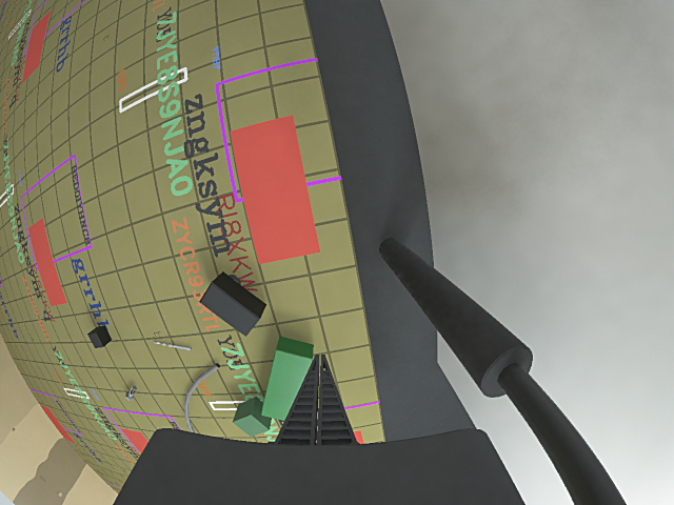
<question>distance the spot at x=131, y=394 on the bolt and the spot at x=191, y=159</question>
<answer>~356 millimeters</answer>
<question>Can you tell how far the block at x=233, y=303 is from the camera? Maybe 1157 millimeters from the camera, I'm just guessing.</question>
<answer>~234 millimeters</answer>
